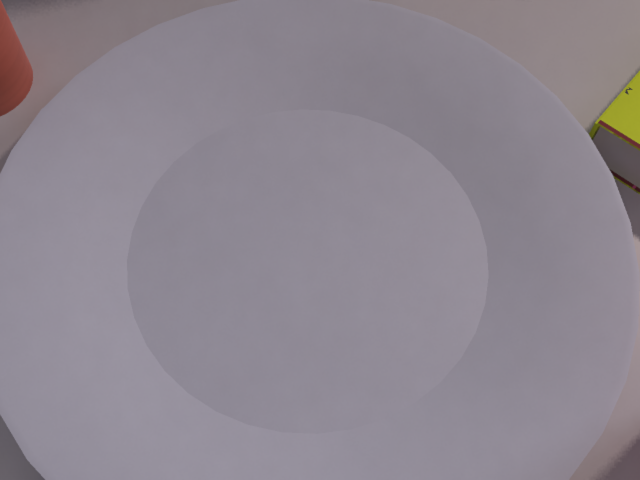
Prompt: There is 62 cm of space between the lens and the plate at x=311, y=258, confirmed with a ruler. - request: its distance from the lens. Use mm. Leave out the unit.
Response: 620

